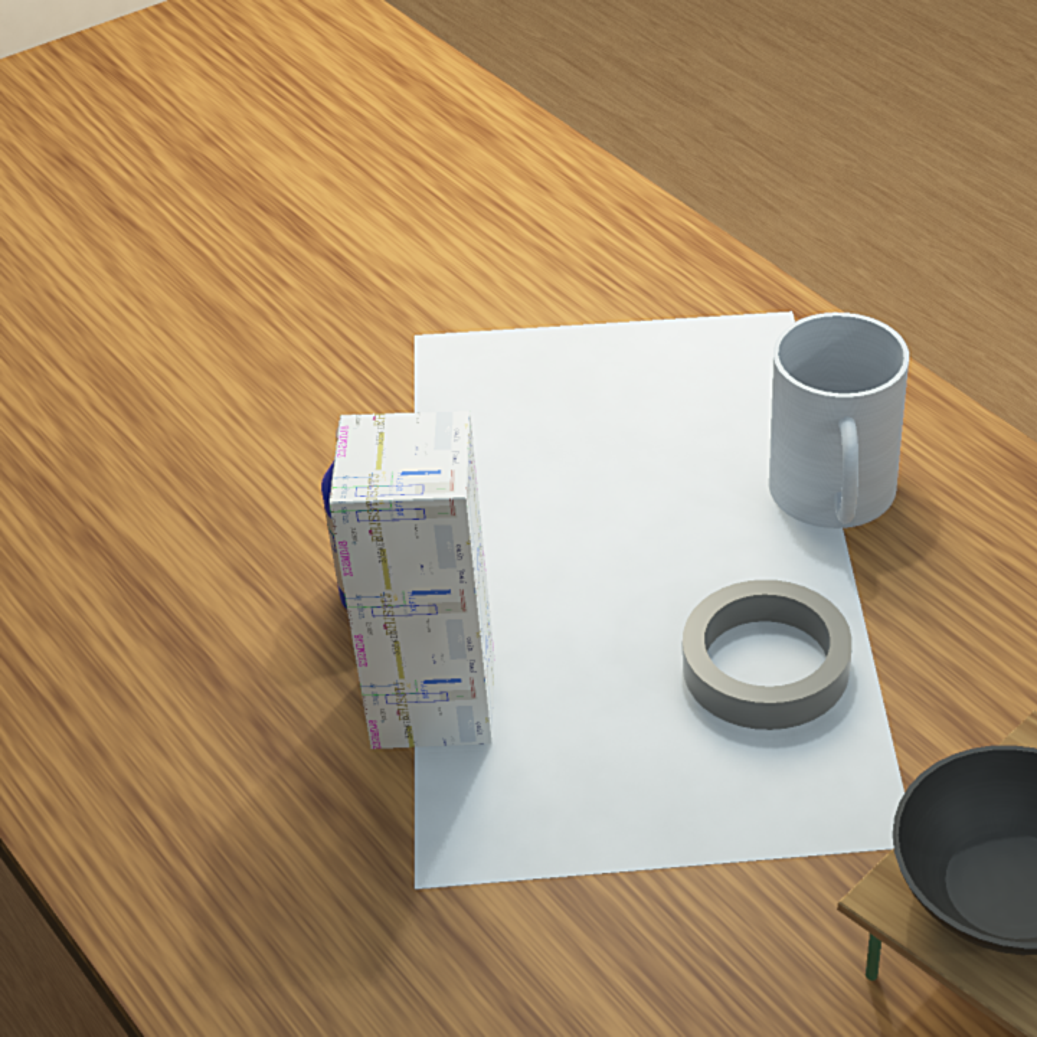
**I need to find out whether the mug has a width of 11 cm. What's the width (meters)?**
0.083 m

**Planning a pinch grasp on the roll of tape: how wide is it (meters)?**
0.1 m

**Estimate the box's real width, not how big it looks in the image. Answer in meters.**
0.077 m

